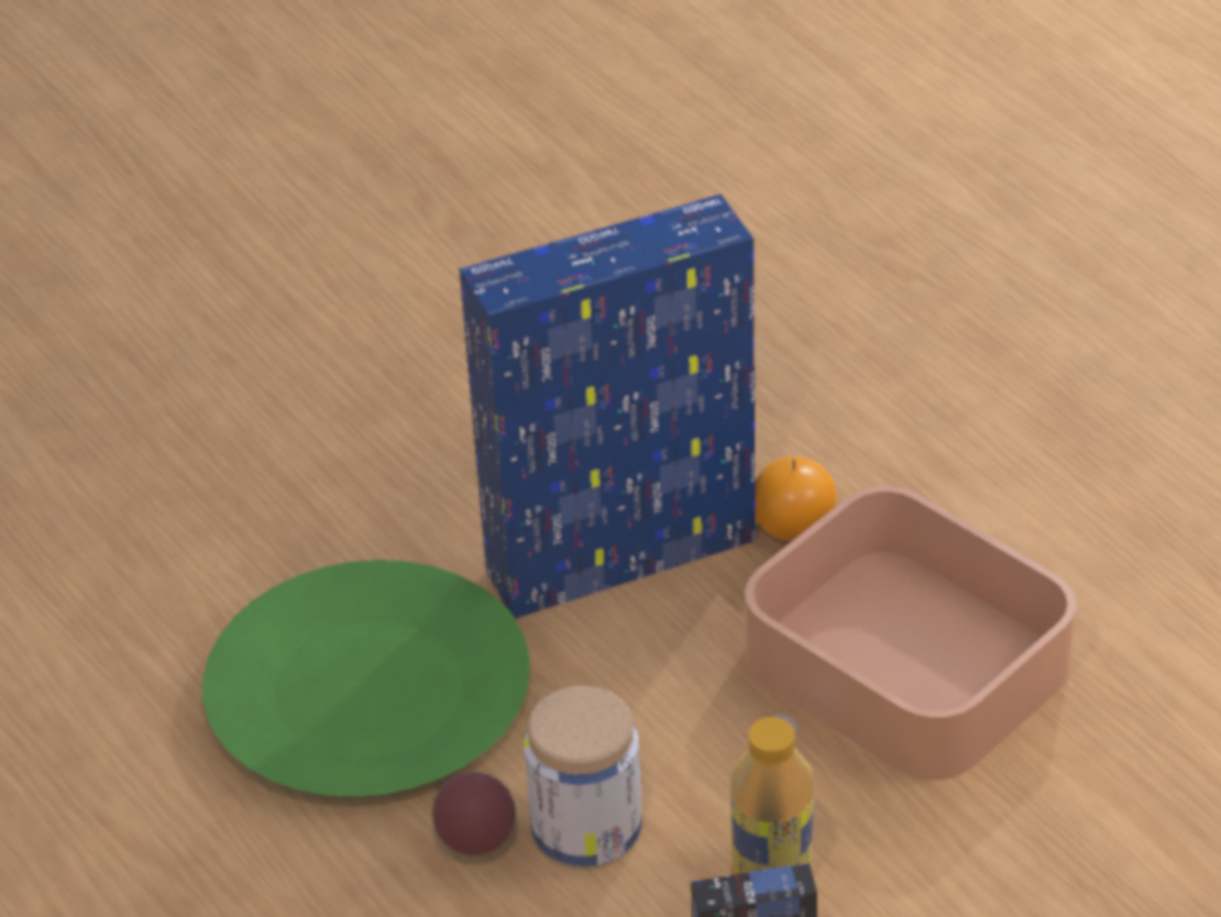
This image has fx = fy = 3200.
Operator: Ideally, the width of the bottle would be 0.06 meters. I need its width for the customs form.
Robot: Around 0.05 meters across.
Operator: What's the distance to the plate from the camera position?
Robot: I'd say 2.28 meters.
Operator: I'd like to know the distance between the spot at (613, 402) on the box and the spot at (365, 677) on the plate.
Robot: approx 0.27 meters
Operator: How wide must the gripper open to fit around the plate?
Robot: About 0.23 meters.
